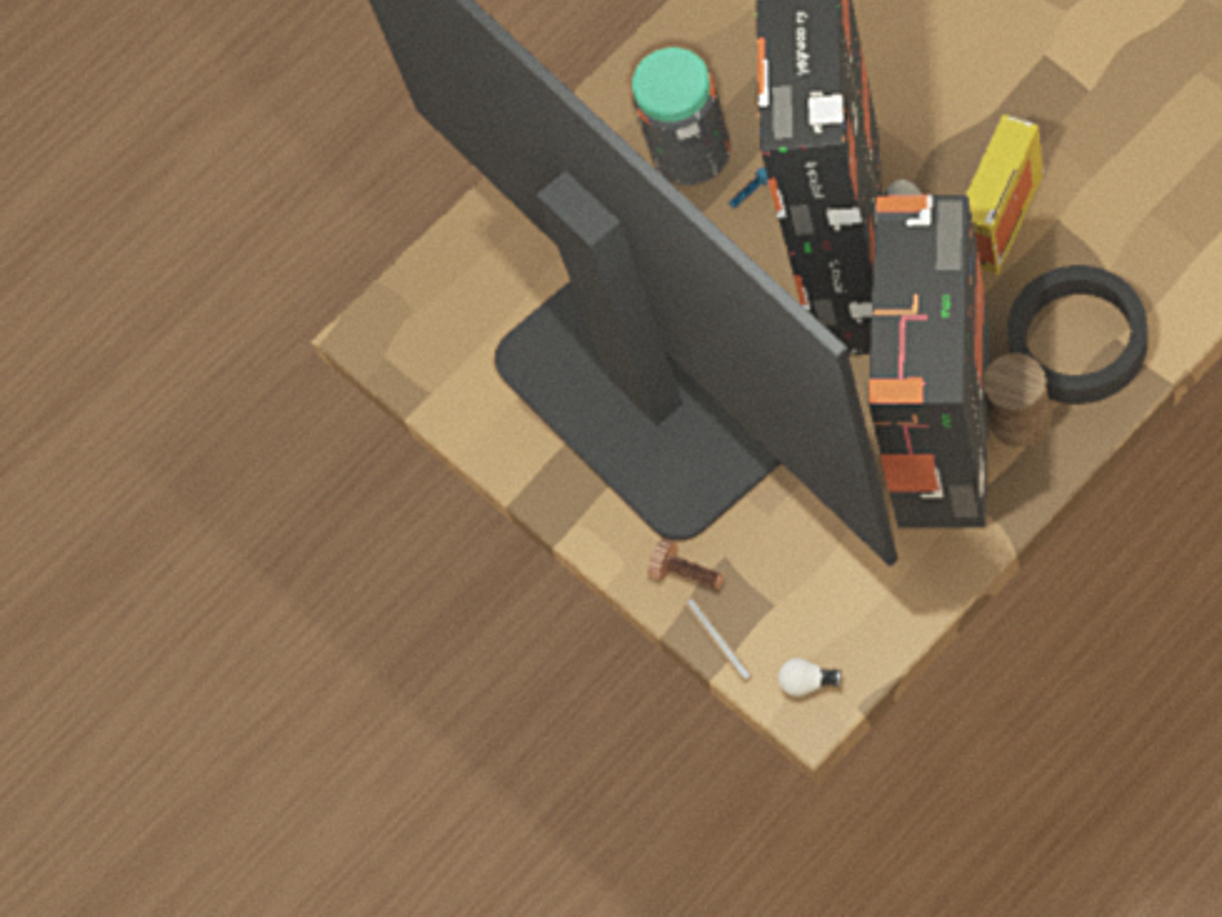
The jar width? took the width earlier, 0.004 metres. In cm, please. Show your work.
0.004 metres can't be right, so I'll go by the picture.
Depth ≈ 241.9 cm
Opposite edges: (643, 127), (718, 105)
Size in the image = √((718 - 643)² + (127 - 105)²) = 78 px
Focal length ≈ 3350 px
Real size = depth · size in the image / focal length = 241.9 · 78 / 3350 = 5.6 cm
